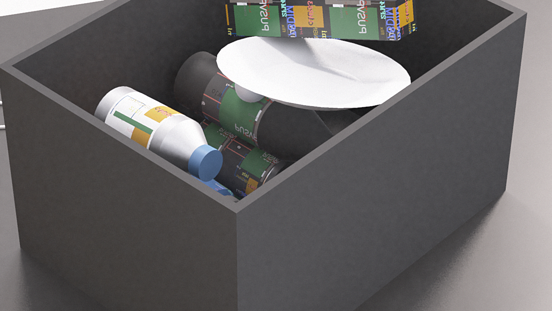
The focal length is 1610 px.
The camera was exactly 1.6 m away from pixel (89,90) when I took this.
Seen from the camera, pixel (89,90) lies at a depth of 1.6 m.
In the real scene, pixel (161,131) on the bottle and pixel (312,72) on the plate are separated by 0.22 m, point to point.
